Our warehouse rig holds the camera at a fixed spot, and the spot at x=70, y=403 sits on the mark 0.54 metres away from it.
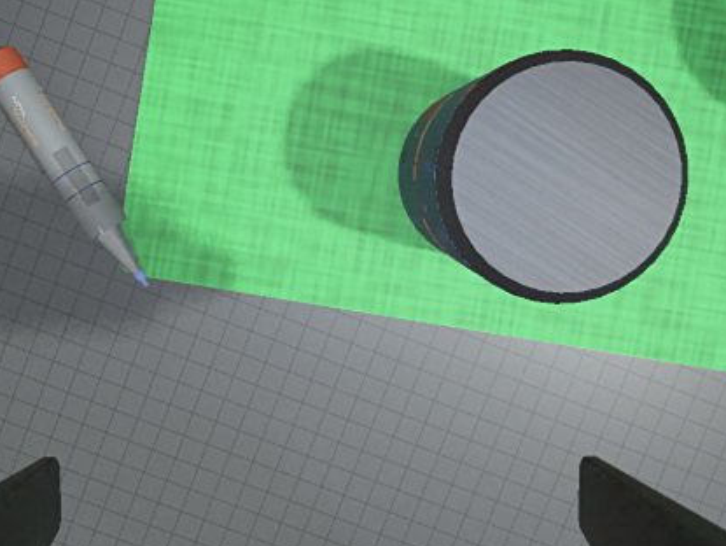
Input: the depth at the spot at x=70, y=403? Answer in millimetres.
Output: 540 millimeters
